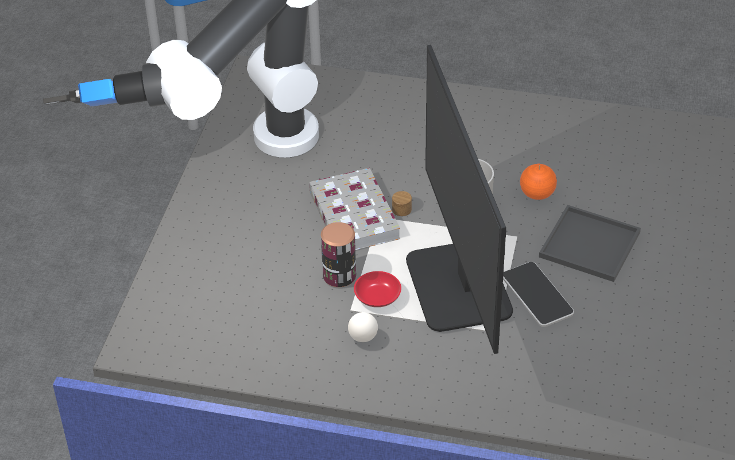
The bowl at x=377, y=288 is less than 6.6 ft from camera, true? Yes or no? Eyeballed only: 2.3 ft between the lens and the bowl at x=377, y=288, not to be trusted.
no
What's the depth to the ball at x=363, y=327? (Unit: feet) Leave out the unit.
9.5
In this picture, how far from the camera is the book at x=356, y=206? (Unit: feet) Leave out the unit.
10.4
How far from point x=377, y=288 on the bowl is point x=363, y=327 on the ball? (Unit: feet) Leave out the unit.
0.5
